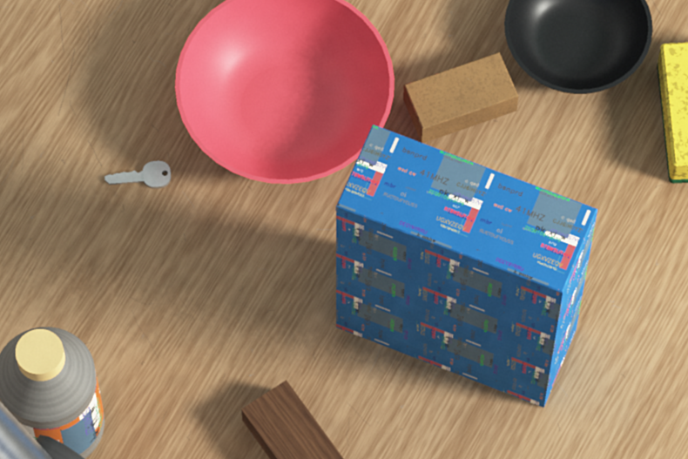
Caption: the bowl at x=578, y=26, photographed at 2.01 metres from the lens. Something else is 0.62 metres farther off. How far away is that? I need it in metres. 2.63
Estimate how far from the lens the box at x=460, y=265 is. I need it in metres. 1.78
